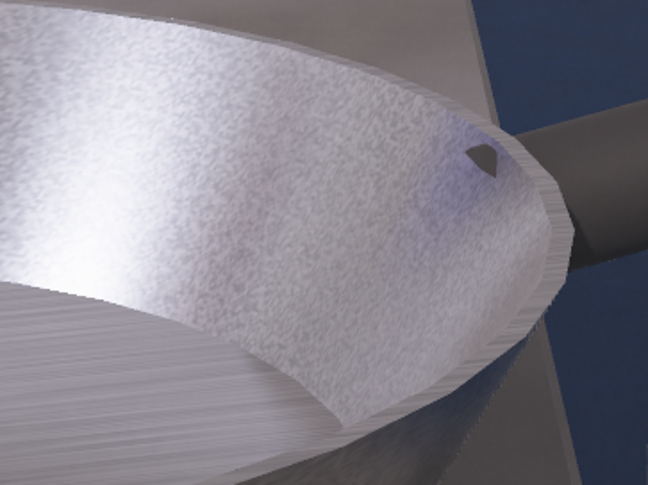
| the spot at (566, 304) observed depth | 233 cm |
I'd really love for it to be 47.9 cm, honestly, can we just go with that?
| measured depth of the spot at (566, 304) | 233 cm |
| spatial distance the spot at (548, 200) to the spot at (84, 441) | 7.8 cm |
